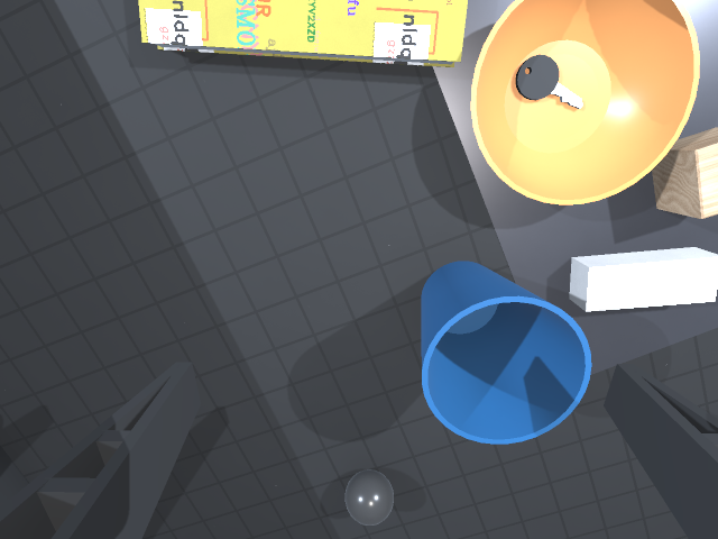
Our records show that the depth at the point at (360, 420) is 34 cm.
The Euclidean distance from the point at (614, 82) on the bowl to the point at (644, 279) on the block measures 13 cm.
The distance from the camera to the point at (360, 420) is 34 cm.
